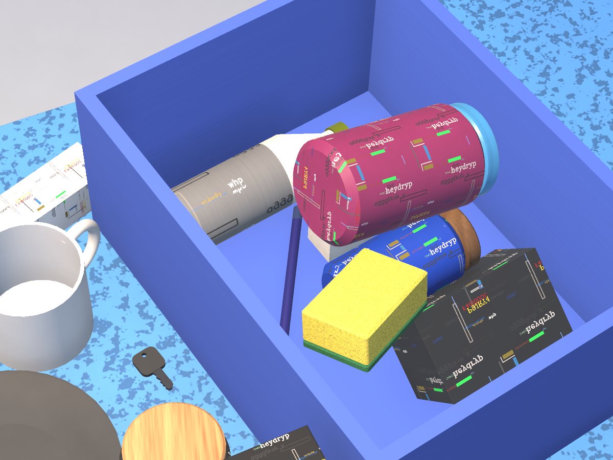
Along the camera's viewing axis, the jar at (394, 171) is 112.8 cm out.
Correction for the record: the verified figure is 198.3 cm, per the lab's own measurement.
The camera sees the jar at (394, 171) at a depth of 198.3 cm.
